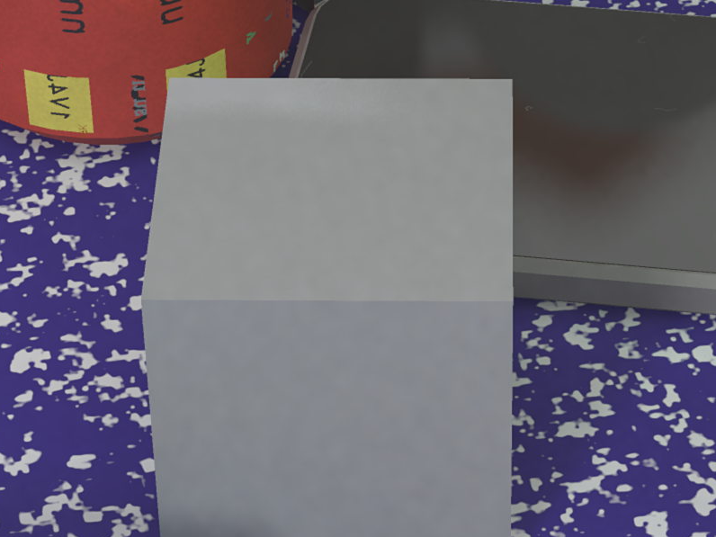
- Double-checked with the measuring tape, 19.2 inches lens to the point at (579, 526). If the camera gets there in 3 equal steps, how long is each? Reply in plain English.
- That would be 6.4 inches.
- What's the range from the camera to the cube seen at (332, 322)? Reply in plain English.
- It's 17.9 inches away.
